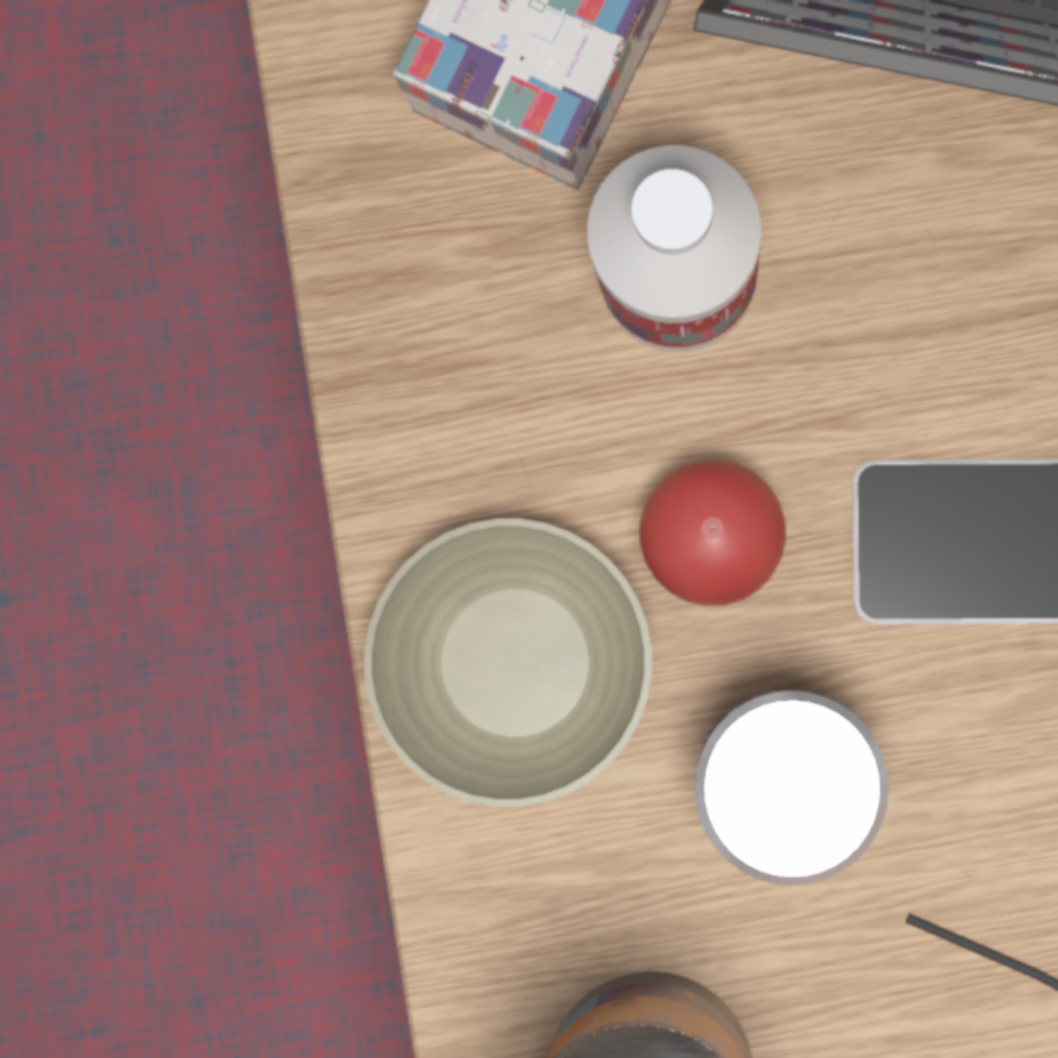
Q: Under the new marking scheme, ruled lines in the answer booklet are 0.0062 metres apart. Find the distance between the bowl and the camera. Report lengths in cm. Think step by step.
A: True size ≈ 11.8 cm
Edge pixels: (365, 662), (650, 662)
Size in pixels = 650 - 365 = 285 px
Focal length ≈ 2290 px
Distance from the camera = focal length · true size / size in pixels = 2290 · 11.8 / 285 = 94.8 cm
